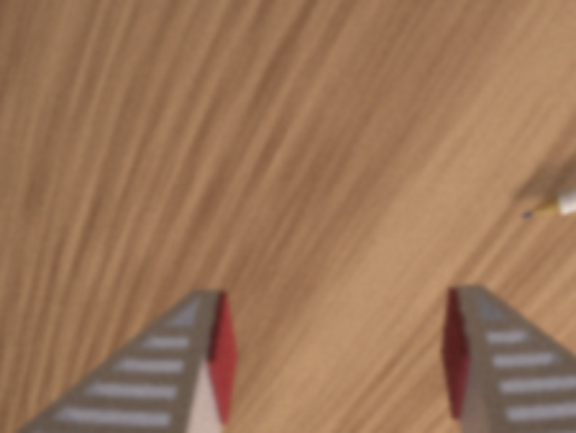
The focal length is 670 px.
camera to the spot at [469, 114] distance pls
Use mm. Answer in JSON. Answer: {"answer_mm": 220}
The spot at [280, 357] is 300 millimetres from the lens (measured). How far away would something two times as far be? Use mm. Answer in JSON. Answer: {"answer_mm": 600}
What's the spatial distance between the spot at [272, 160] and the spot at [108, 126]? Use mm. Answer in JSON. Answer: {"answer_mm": 60}
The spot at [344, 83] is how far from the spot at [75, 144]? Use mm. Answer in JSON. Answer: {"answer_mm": 100}
